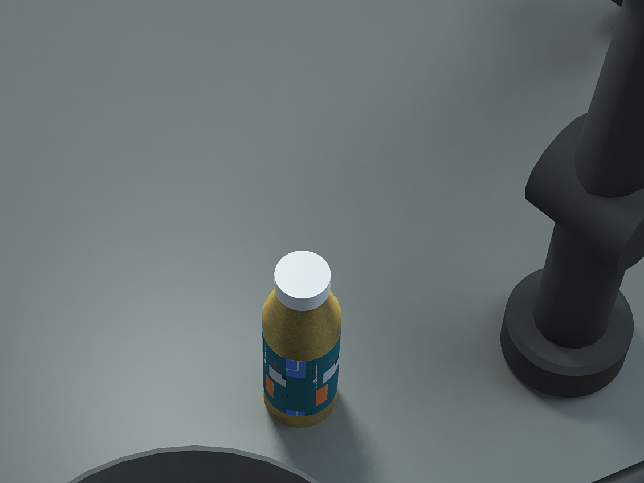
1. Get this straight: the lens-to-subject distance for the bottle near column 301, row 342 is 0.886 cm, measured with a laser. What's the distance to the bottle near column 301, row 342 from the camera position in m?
It looks closer to 0.886 m, so I'd double-check that 0.886 cm.
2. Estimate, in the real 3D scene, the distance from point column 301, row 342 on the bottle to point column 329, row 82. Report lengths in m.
0.281 m.
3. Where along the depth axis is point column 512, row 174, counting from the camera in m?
1.075 m.
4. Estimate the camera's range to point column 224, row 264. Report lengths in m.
1.031 m.
